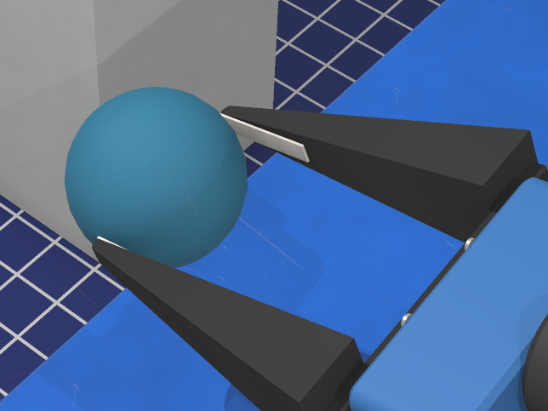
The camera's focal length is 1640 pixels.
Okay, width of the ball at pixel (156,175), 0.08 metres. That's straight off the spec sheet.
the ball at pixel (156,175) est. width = 0.08 metres
